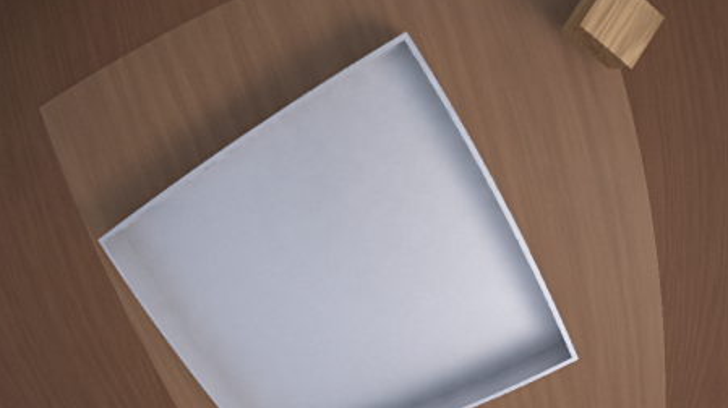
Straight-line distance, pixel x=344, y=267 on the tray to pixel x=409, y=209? 3.9 centimetres.
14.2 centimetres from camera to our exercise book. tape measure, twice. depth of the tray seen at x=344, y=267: 21.9 centimetres.
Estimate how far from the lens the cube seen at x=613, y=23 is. 15.8 centimetres.
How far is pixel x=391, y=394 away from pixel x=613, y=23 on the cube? 19.2 centimetres.
